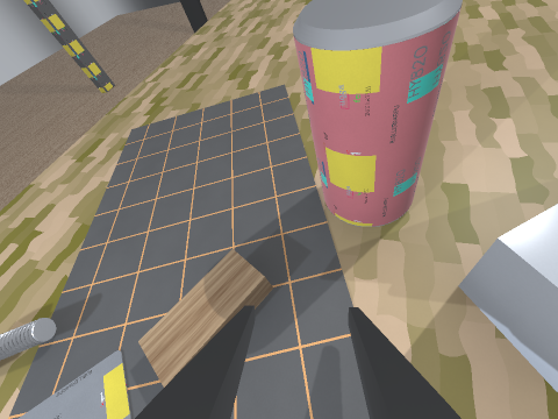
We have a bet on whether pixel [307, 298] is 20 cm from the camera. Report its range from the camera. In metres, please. 0.155
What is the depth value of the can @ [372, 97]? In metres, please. 0.097
